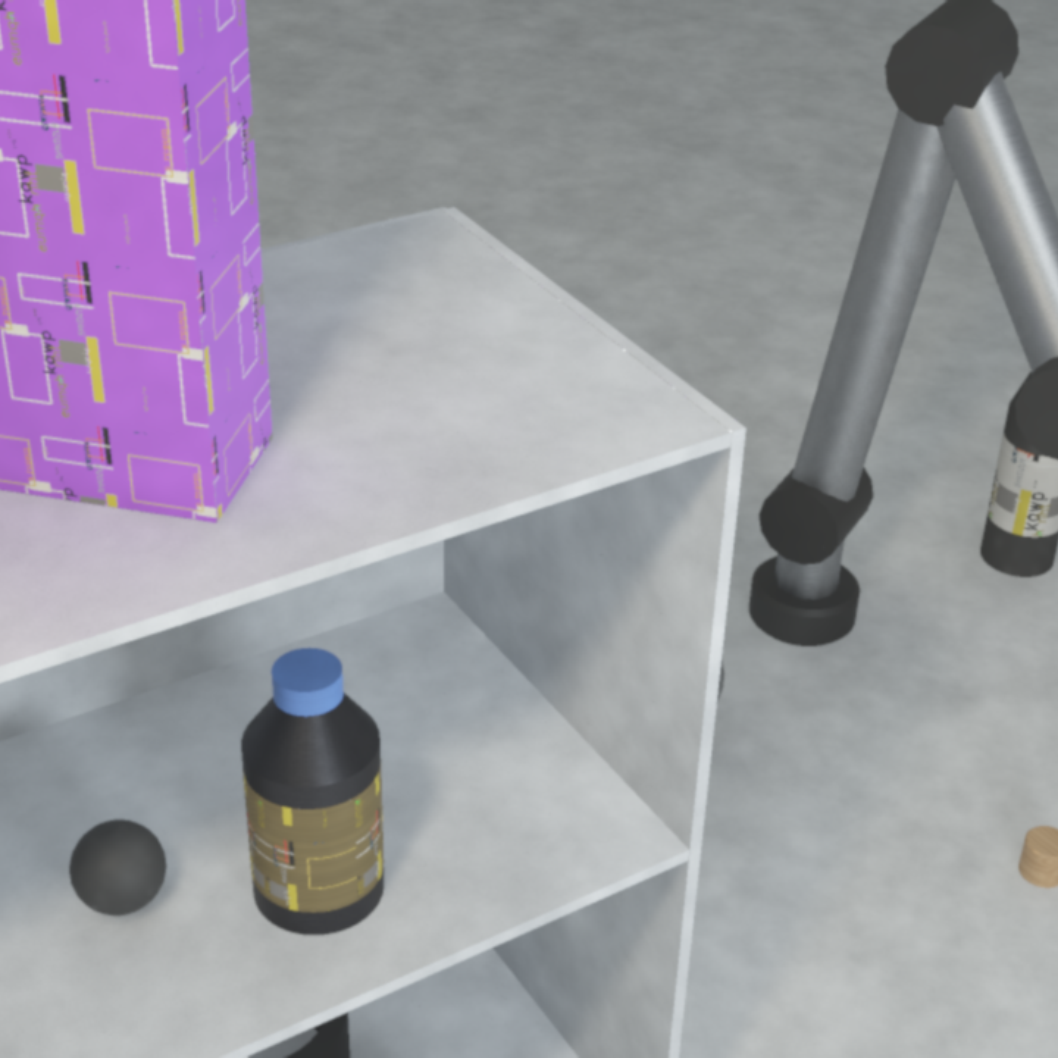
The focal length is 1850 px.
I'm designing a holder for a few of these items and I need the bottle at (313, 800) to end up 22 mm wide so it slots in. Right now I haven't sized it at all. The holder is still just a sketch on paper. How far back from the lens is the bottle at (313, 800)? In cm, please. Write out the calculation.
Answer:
Real span ≈ 5.8 cm
Opposite edges: (246, 795), (381, 788)
Span in the image = √((381 - 246)² + (795 - 788)²) = 135 px
Depth = focal length · real span / span in the image = 1850 · 5.8 / 135 = 79.5 cm
